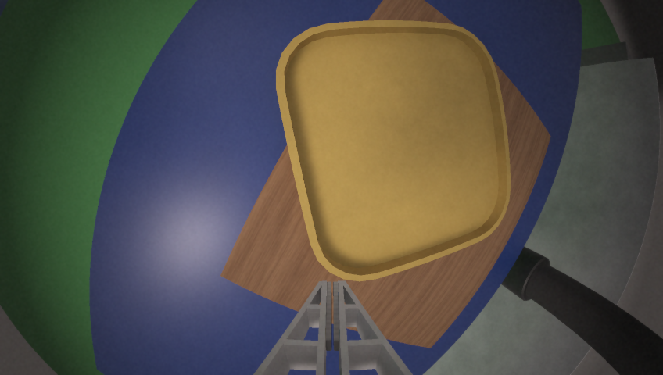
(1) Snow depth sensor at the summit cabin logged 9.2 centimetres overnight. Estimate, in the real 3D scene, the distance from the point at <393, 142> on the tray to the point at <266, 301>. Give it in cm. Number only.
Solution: 22.6
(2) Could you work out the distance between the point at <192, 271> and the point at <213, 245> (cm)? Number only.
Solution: 4.7
